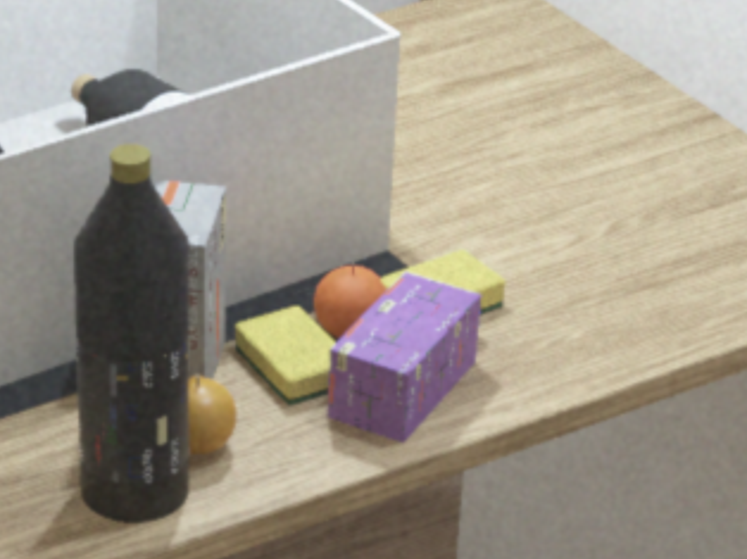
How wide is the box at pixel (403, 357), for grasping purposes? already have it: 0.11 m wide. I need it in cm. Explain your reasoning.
True size = 11.0 cm, as given
There's nothing to calculate: the width is 11.0 cm.
